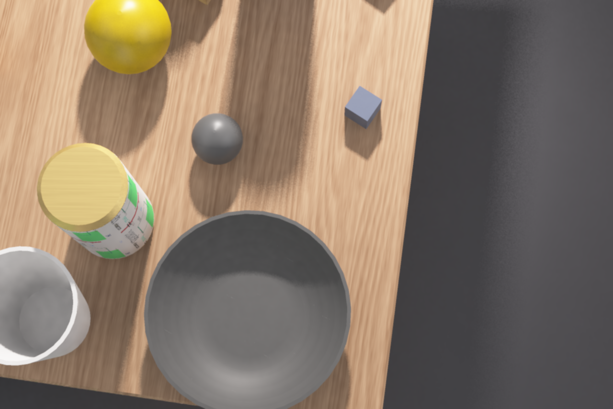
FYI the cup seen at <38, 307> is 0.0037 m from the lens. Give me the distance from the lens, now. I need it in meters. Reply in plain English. I think there's been a mix-up: it looks like 0.814 m, not 0.0037 m.
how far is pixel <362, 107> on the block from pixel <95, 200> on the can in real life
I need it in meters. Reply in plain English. 0.242 m or so.
